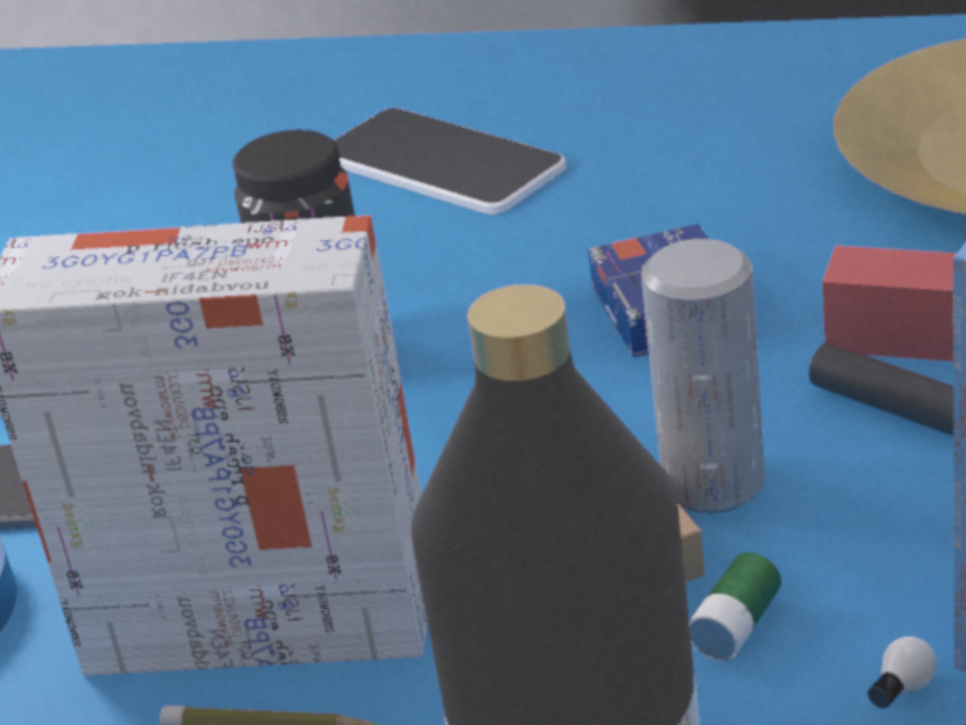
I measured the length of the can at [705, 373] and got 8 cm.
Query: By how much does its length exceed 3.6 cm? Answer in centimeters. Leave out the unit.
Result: 4.4
